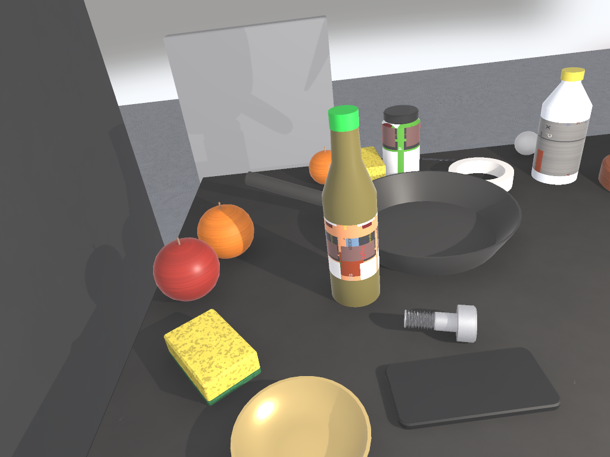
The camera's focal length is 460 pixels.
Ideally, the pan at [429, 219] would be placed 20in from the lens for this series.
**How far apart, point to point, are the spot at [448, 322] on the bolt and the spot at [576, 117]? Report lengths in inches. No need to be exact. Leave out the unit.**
17

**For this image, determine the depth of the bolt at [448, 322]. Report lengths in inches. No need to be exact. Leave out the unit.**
19

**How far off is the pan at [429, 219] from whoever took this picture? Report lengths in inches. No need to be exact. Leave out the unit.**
27

